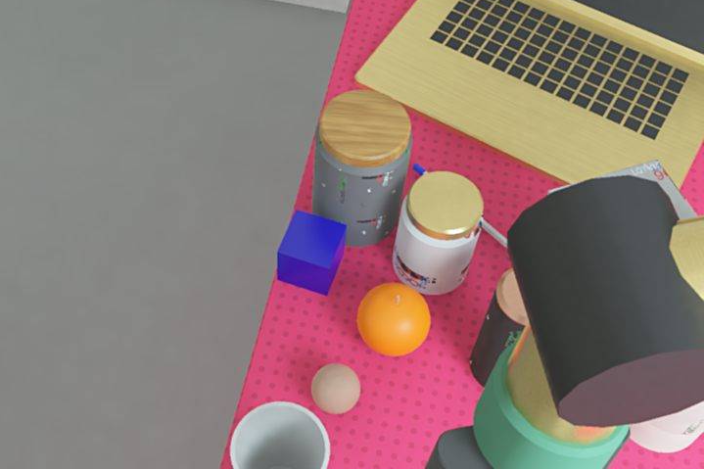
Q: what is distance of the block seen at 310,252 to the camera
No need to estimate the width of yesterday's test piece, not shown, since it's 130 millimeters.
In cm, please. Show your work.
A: Real span ≈ 5.6 cm
Endpoints: (281, 242), (340, 261)
Apparent span = √((340 - 281)² + (261 - 242)²) = 62 px
Focal length ≈ 930 px
Distance = focal length × real span / apparent span = 930 × 5.6 / 62 = 84.0 cm
